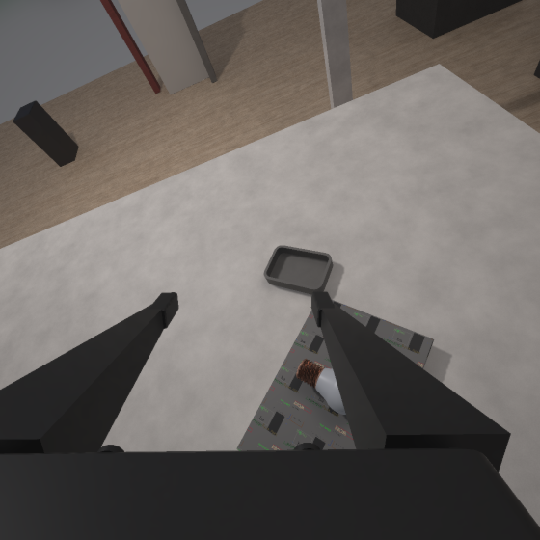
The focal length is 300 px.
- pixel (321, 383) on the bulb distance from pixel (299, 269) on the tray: 8 inches
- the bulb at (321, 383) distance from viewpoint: 13 inches
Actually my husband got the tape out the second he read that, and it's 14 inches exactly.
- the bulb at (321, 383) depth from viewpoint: 14 inches
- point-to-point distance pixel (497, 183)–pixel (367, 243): 9 inches
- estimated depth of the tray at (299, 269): 20 inches
